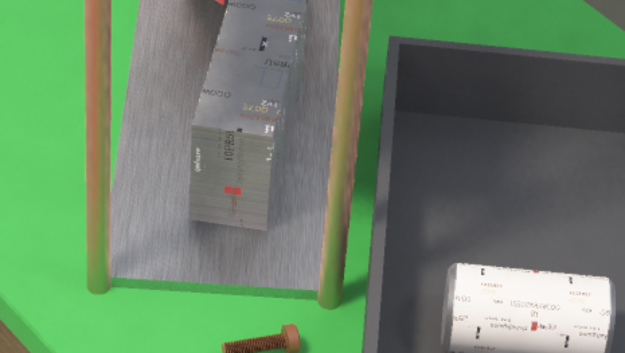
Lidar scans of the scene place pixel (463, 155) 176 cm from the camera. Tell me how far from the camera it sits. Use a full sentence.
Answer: The camera is separated from pixel (463, 155) by 176 cm.
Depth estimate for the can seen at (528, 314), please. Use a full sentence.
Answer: The distance between the lens and the can seen at (528, 314) is 155 cm.
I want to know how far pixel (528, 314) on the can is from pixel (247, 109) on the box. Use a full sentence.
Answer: The straight-line distance between pixel (528, 314) on the can and pixel (247, 109) on the box is 26 cm.
